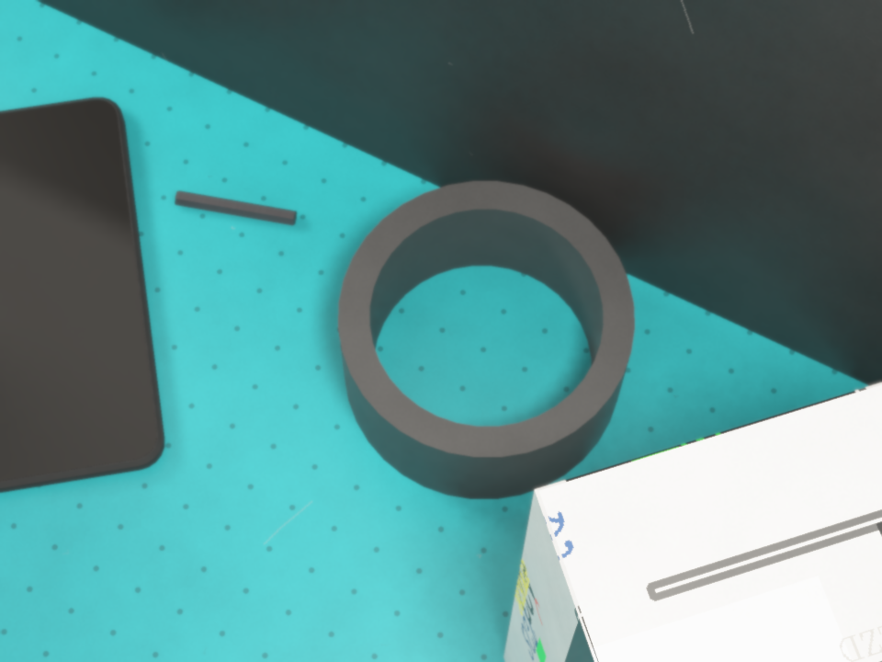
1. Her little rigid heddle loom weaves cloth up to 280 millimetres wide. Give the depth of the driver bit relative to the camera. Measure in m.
Around 0.67 m.
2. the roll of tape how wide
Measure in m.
Around 0.094 m.
